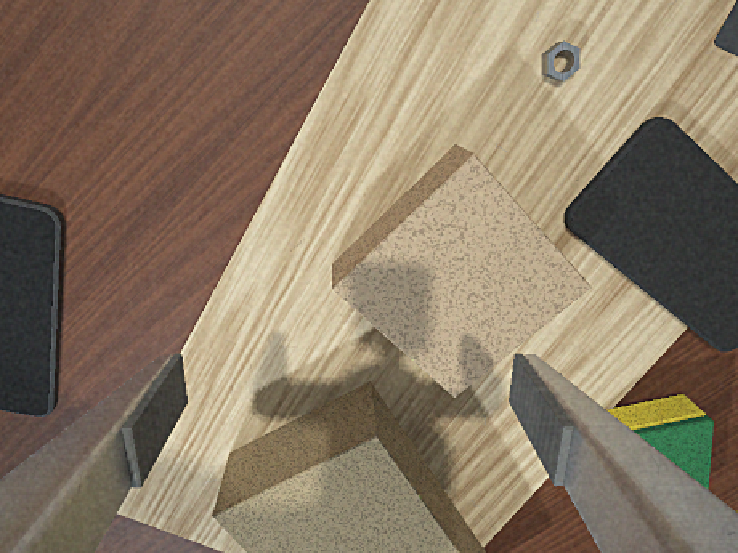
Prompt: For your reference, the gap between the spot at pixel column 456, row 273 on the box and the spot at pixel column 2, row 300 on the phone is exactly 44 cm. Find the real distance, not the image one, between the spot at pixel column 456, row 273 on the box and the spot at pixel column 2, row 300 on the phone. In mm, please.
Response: 440

